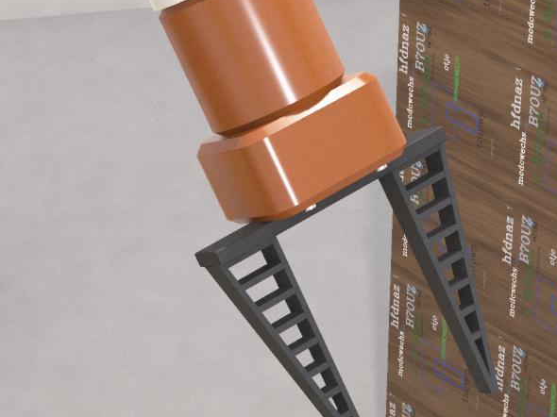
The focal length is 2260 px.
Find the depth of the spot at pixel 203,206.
3264 mm.

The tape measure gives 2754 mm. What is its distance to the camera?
2754 mm.

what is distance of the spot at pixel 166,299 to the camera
2575 mm.

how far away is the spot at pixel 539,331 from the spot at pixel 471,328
1201 mm.

